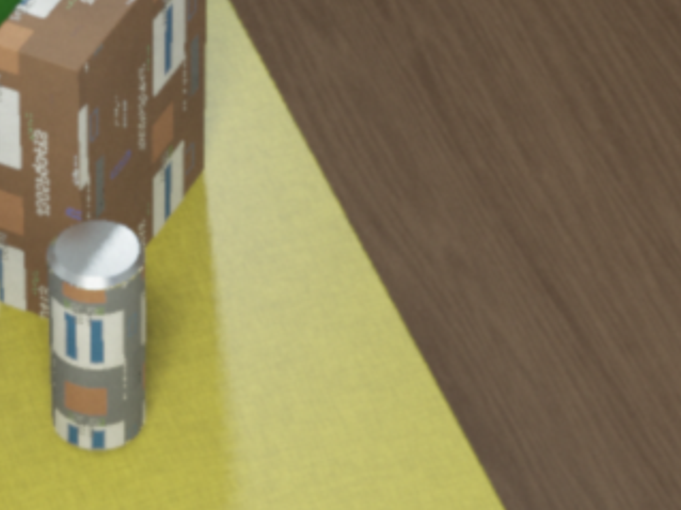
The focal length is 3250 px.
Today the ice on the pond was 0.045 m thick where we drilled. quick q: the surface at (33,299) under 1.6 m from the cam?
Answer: nope
